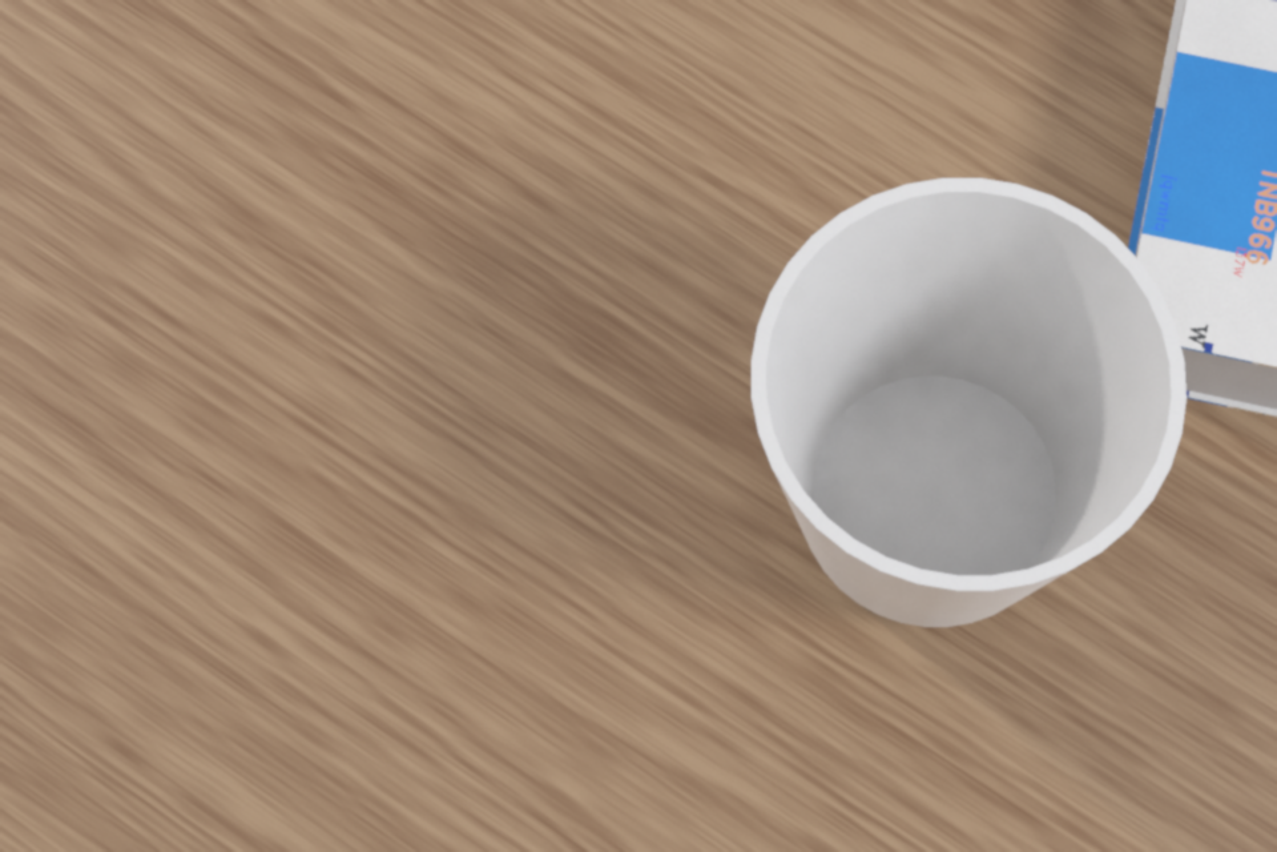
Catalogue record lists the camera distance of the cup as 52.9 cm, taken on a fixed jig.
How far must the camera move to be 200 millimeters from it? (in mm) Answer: 329 millimeters
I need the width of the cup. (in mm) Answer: 67 millimeters
